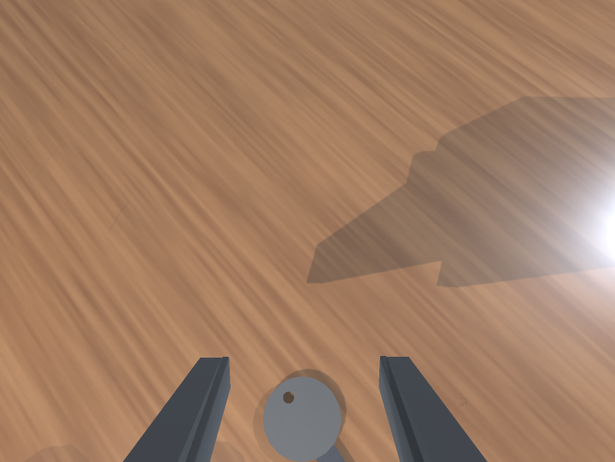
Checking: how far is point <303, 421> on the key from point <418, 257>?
0.076 metres

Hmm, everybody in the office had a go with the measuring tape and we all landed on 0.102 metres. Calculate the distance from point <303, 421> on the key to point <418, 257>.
0.102 metres

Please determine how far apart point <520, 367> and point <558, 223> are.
0.082 metres

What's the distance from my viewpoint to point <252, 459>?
0.198 metres

